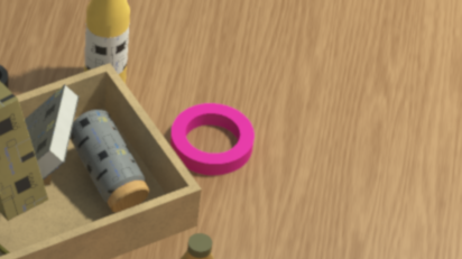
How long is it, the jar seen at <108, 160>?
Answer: 0.14 meters
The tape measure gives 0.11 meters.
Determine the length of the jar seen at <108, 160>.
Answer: 0.11 meters
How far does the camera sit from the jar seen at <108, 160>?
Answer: 1.98 meters
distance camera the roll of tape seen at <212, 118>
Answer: 2.08 meters
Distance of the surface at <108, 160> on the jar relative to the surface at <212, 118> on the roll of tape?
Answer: 0.16 meters
